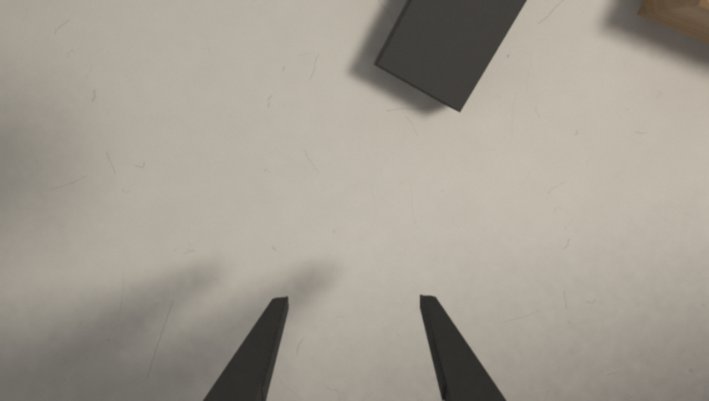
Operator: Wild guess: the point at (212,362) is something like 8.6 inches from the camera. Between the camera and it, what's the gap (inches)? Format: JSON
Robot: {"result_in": 8.5}
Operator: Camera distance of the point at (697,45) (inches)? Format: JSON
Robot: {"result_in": 7}
